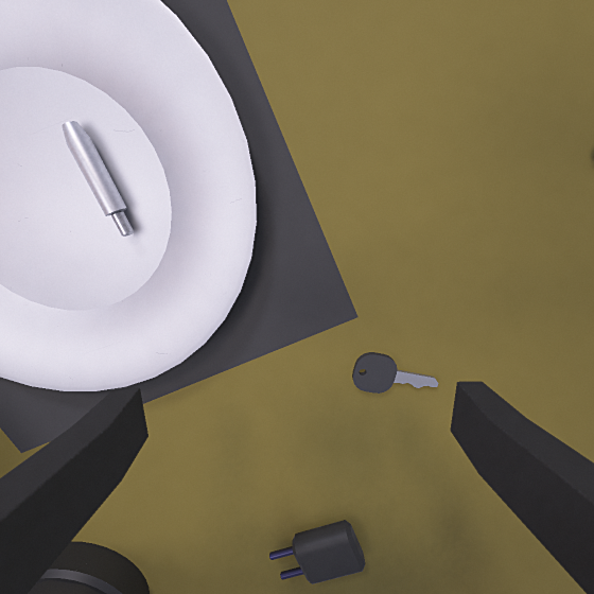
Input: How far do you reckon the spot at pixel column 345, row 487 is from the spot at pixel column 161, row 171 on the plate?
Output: 205 mm
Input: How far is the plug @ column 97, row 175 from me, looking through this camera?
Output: 142 mm
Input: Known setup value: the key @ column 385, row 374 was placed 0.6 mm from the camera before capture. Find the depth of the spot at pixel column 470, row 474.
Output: 205 mm
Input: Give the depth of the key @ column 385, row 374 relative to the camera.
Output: I think there's been a mix-up: it looks like 181 mm, not 0.6 mm.
